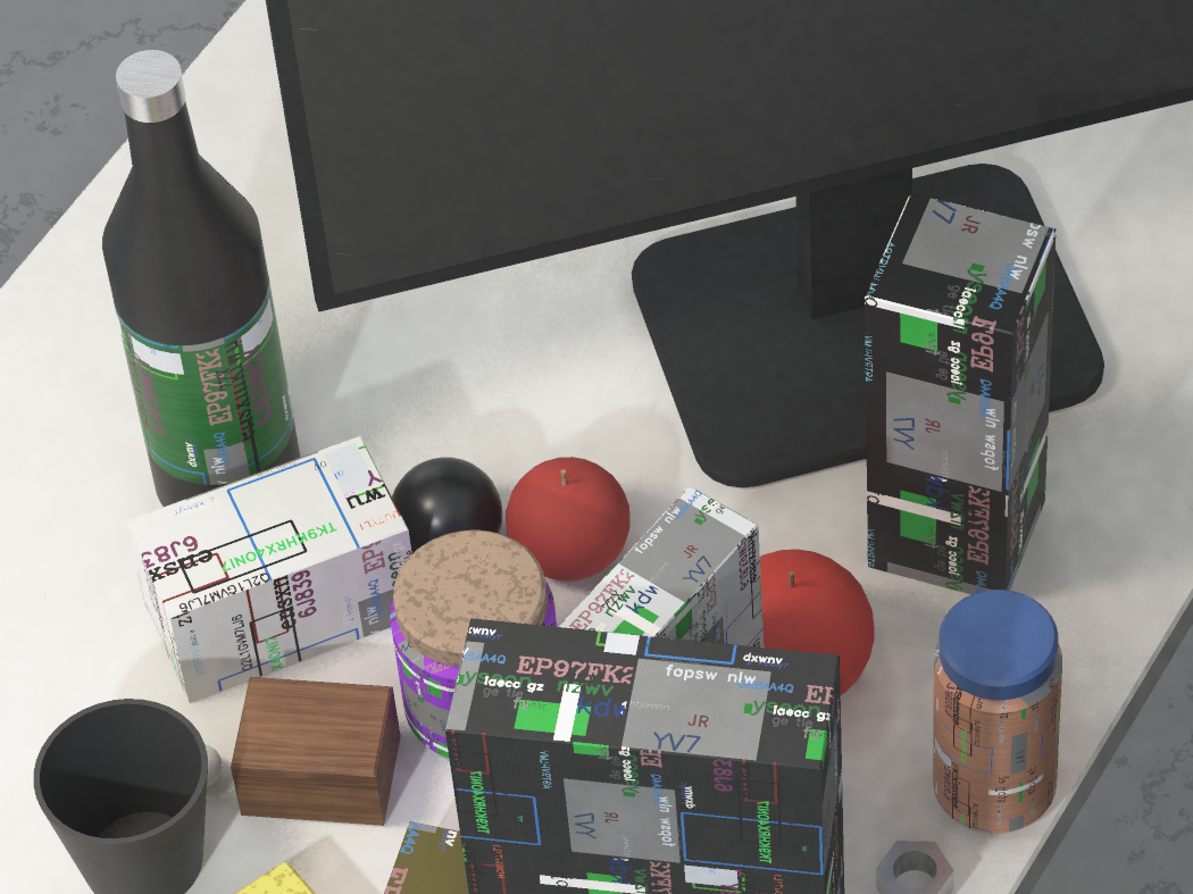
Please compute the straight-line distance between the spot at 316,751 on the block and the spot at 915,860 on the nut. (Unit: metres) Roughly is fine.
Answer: 0.3 m.
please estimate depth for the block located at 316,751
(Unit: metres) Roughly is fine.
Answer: 2.1 m.
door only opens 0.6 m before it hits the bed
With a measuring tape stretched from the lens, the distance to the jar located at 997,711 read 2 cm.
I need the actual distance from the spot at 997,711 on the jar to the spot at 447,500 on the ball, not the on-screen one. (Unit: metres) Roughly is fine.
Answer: 0.3 m.
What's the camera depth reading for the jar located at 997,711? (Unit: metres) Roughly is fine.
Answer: That 2 cm doesn't fit this picture. I'd estimate 2 m.
